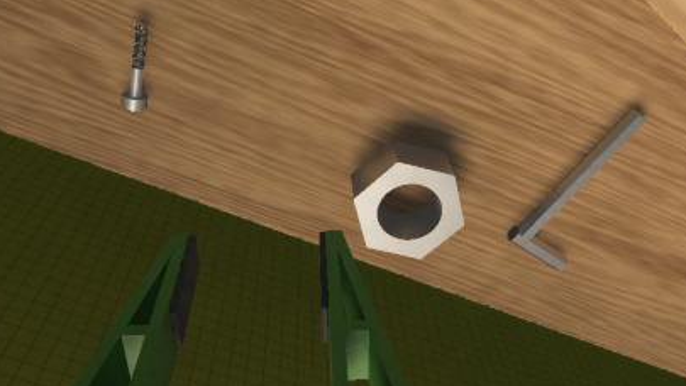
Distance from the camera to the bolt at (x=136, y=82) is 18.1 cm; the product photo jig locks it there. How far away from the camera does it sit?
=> 18.1 cm
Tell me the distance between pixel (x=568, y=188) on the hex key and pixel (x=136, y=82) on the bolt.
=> 13.4 cm
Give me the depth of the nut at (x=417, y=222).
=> 20.6 cm
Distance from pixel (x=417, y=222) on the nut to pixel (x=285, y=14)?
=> 7.6 cm
